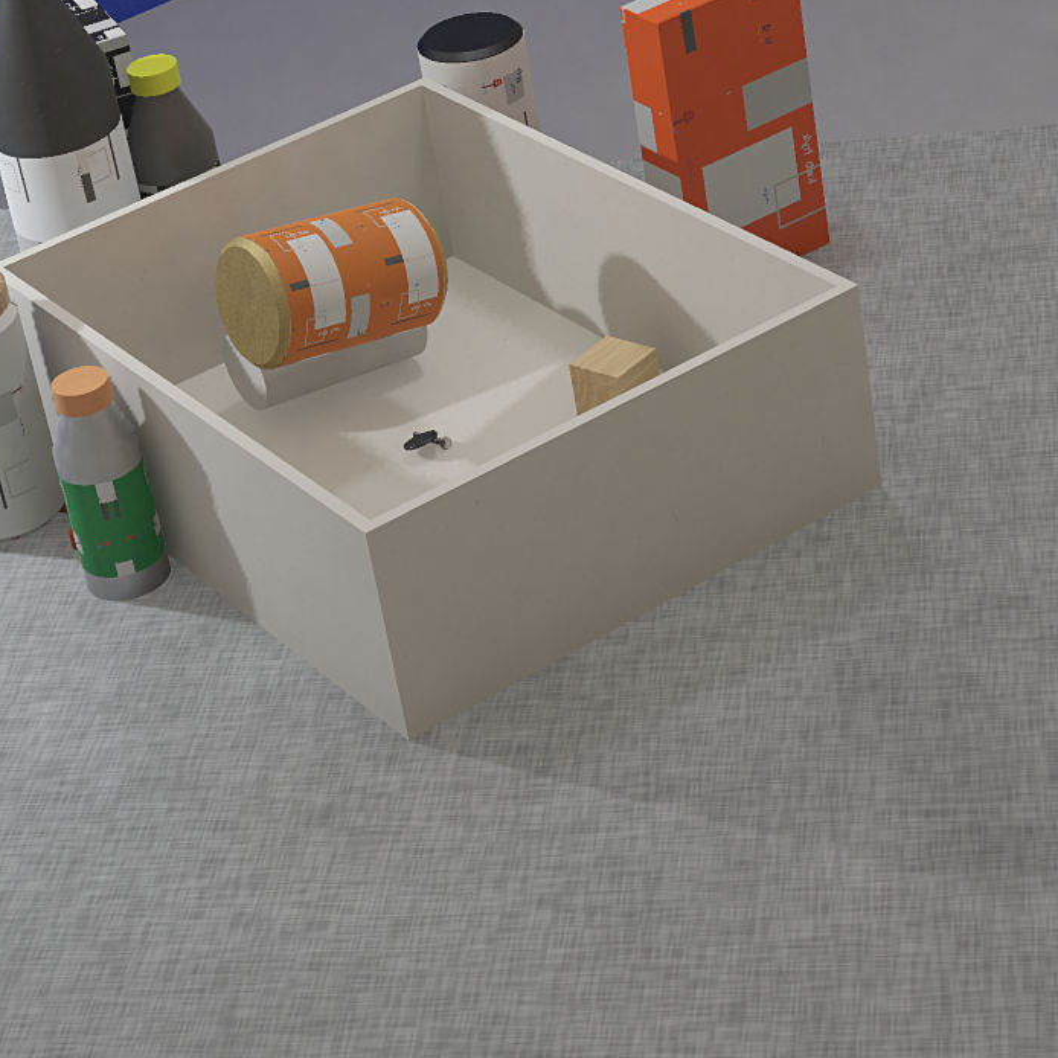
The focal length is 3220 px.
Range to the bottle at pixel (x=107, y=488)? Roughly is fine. 167cm
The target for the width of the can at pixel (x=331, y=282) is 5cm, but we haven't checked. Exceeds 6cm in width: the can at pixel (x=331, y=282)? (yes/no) yes
